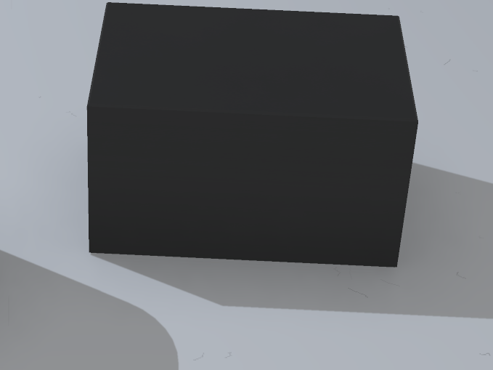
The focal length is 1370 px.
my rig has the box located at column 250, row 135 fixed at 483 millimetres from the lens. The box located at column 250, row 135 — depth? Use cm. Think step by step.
Distance = 48.3 cm, as given
So the depth is 48.3 cm.
